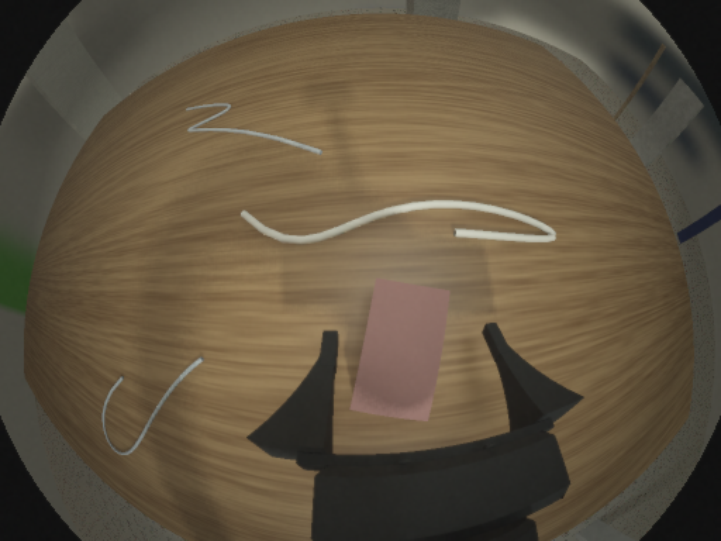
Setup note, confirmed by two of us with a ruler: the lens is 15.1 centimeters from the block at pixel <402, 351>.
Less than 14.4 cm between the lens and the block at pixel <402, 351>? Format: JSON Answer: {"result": false}
